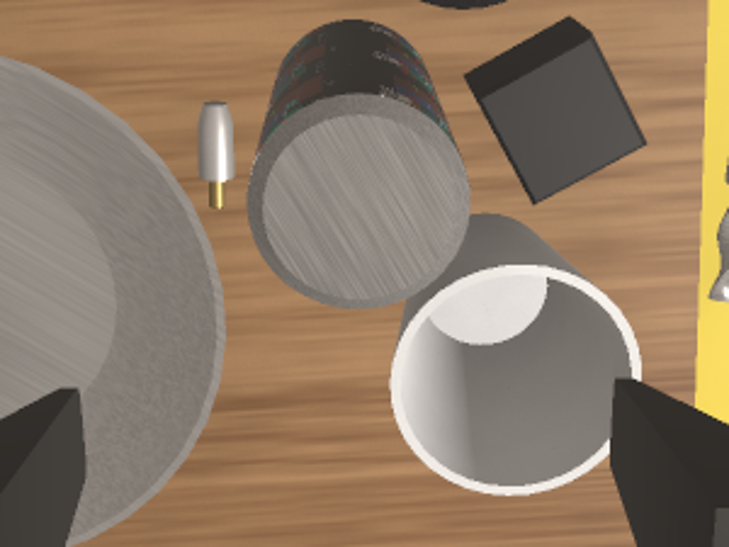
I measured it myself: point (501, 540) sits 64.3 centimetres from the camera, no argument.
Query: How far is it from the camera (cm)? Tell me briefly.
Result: Depth: 64.3 cm.
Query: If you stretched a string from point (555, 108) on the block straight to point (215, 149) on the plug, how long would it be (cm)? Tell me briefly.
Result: 15.3 cm
